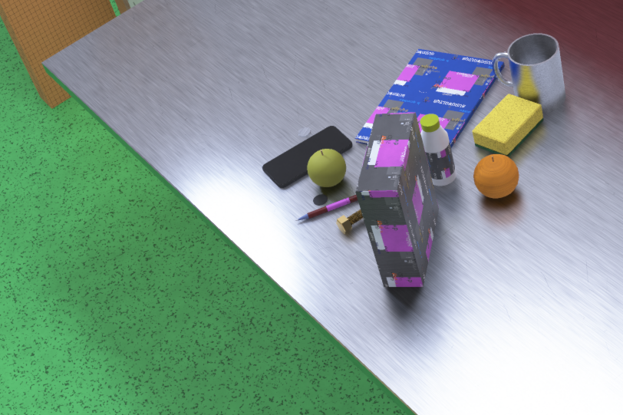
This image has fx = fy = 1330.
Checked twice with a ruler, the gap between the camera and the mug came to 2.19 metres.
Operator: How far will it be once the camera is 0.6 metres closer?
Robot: 1.59 metres
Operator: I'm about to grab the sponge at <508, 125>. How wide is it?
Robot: Around 0.08 metres
